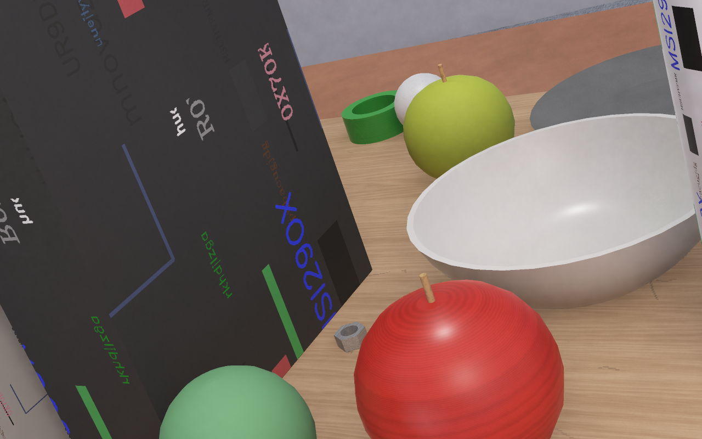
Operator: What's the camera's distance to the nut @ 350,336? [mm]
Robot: 454 millimetres
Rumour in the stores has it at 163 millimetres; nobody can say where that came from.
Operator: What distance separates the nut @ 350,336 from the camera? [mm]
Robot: 454 millimetres
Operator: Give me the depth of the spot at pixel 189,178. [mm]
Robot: 409 millimetres
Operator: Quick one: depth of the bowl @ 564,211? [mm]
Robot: 494 millimetres
